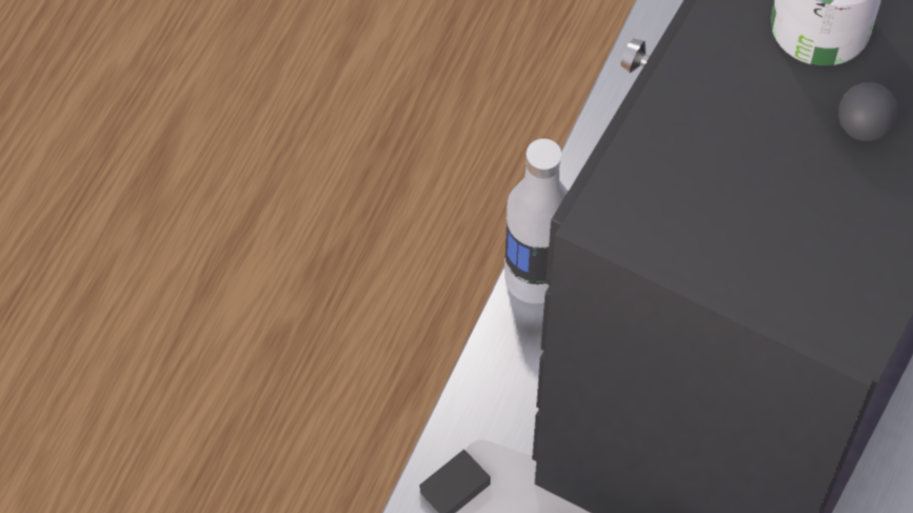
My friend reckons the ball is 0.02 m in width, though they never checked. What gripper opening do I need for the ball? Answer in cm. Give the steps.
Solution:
Distance from the camera ~ 162.0 cm
Endpoints: (847, 132), (889, 90)
Span in pixels = sqrt((889 - 847)**2 + (132 - 90)**2) = 59 px
Focal length ~ 2240 px
Real span = distance from the camera * span in pixels / focal length = 162.0 * 59 / 2240 = 4.3 cm
